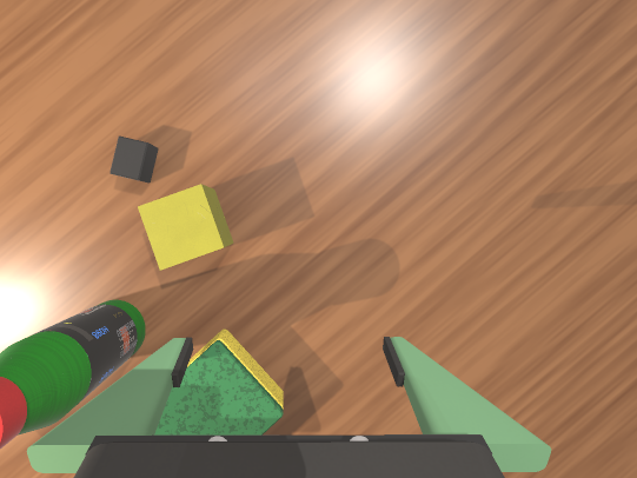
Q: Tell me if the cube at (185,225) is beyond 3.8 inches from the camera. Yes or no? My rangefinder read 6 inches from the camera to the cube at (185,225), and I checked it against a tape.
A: yes
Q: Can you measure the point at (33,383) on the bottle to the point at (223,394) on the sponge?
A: Straight line: 3.1 inches.
